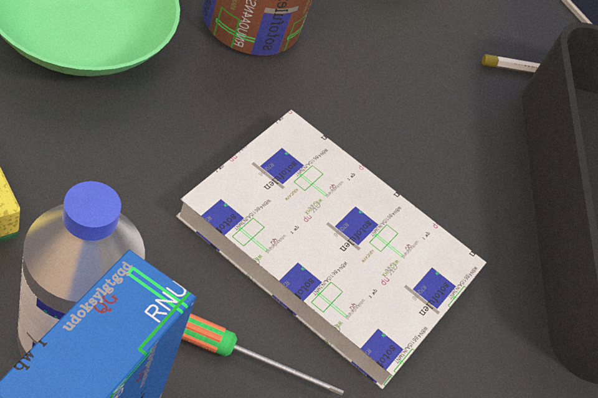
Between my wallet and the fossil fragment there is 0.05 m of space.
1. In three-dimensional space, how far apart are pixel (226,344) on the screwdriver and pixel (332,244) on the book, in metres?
0.115 meters
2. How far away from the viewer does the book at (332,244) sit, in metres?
0.706 meters
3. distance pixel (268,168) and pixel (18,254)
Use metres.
0.193 meters
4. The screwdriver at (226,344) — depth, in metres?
0.643 meters
